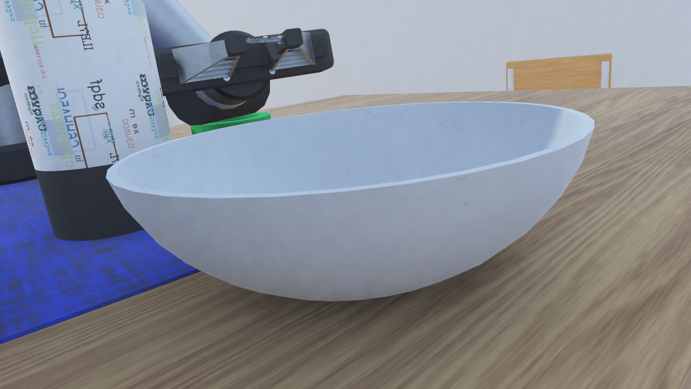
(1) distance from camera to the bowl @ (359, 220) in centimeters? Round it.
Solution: 11 centimeters from the camera.
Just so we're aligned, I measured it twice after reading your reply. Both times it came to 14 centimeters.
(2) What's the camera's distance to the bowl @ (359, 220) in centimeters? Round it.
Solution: I'll go with the given 14 centimeters.
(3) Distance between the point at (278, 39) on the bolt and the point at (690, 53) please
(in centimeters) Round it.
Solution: Straight line: 533 centimeters.
